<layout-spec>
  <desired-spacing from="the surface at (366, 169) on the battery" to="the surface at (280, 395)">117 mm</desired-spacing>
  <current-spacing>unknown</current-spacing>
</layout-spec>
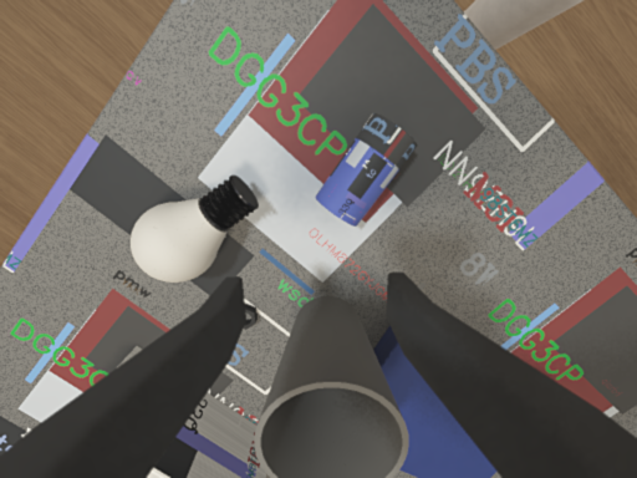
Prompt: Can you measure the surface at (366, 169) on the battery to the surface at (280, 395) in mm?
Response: 124 mm

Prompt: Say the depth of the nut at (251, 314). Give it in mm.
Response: 231 mm

